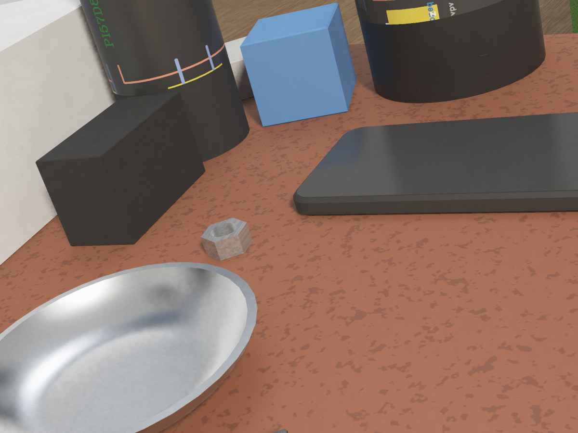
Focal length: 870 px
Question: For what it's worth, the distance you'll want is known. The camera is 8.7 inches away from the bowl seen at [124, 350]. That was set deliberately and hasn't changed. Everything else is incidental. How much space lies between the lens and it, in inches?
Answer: 8.7

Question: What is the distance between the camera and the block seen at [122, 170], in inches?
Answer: 11

